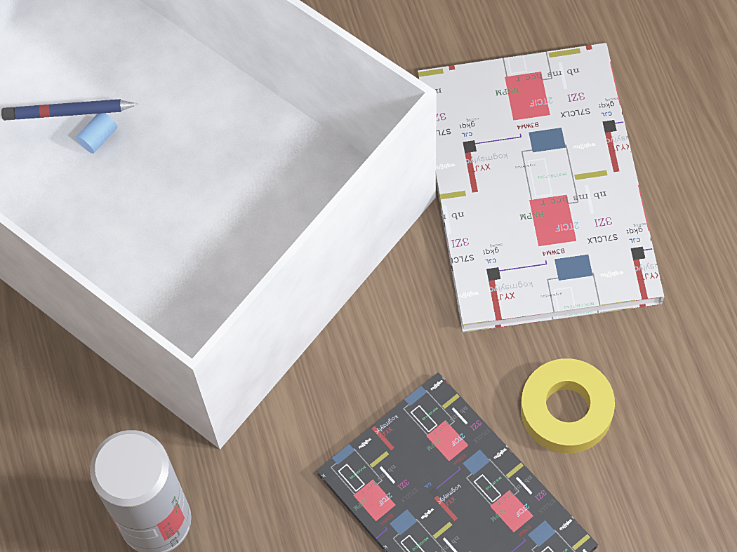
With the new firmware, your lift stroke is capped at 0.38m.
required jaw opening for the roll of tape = 0.07m.
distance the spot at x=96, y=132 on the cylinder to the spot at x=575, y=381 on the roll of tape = 0.42m.
